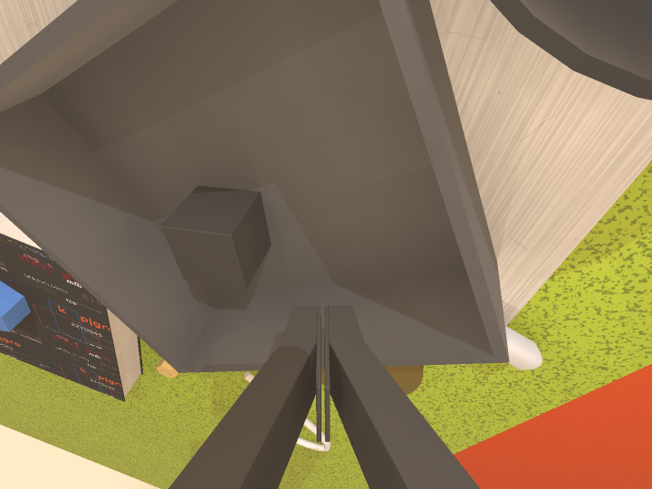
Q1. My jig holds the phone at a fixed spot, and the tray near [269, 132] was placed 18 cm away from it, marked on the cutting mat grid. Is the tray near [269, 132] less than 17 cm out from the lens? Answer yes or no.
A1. No

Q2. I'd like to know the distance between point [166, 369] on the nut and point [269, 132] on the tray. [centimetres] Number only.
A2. 32

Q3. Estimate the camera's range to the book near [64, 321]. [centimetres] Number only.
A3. 31

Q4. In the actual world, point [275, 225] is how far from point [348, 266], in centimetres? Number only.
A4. 5

